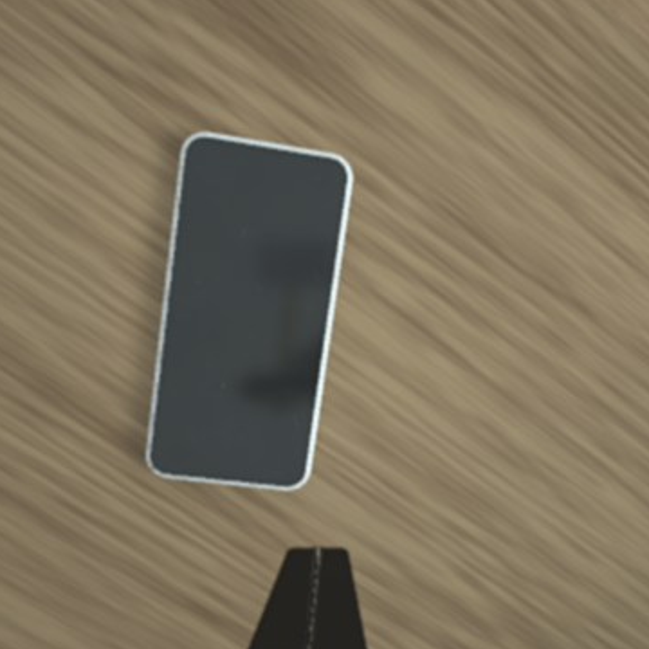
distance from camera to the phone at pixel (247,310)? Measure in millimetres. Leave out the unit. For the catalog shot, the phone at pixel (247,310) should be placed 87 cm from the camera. 245
